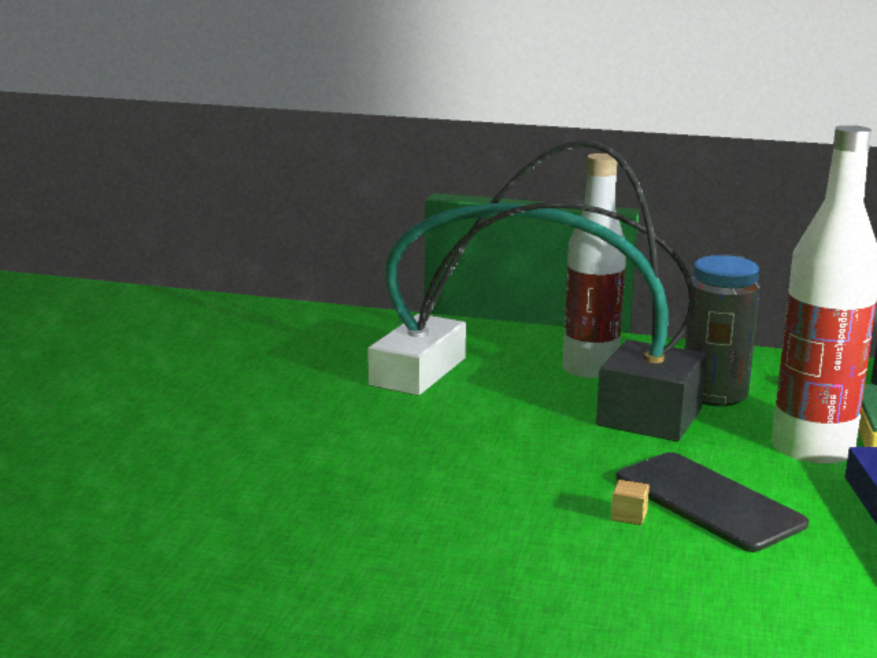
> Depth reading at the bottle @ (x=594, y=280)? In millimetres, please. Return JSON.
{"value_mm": 1306}
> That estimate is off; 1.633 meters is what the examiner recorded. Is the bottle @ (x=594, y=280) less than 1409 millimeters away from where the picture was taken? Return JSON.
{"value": false}
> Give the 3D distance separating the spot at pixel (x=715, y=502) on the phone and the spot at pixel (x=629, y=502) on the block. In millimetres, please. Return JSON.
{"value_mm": 102}
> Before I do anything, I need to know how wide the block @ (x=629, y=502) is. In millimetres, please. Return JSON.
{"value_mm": 35}
